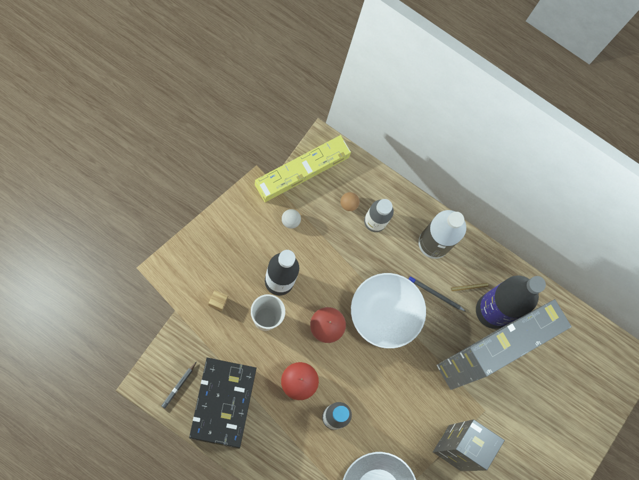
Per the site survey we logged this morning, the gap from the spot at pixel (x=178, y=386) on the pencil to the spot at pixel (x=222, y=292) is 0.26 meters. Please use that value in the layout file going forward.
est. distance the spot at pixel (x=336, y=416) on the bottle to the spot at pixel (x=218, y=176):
1.6 meters
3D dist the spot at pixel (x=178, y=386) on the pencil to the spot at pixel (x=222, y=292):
0.26 meters
